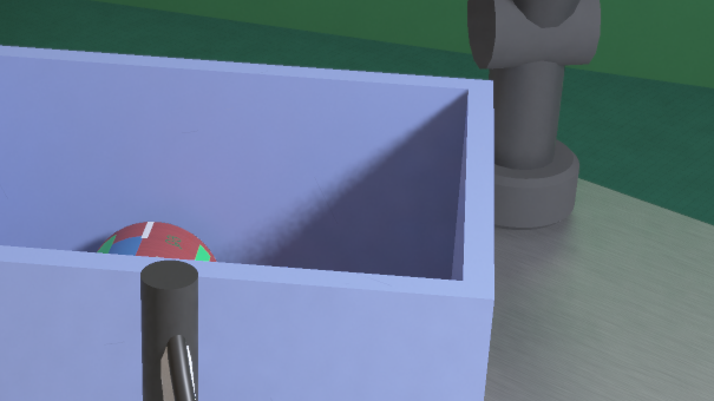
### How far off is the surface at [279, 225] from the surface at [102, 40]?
Roughly 277.2 centimetres in a straight line.

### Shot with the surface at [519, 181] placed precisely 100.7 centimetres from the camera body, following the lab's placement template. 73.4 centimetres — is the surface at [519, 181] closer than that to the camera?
no

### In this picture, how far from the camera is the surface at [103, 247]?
That's 81.2 centimetres.

